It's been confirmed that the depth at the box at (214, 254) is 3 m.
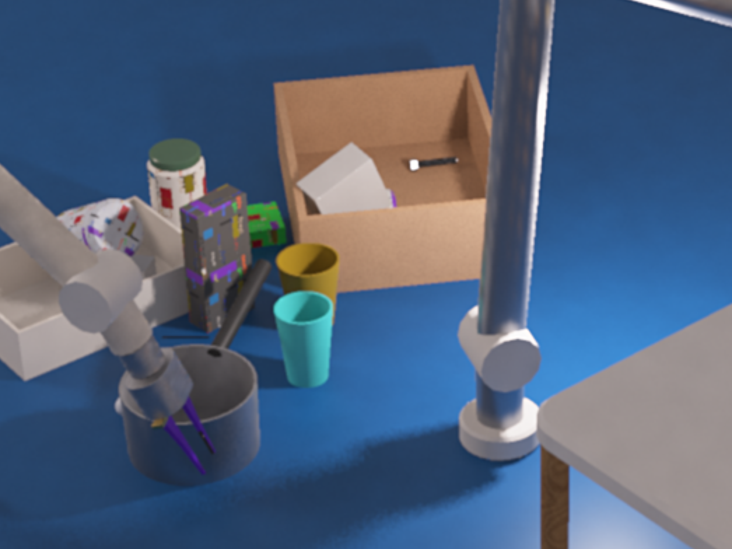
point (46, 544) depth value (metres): 2.7
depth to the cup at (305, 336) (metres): 2.88
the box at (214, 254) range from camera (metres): 3
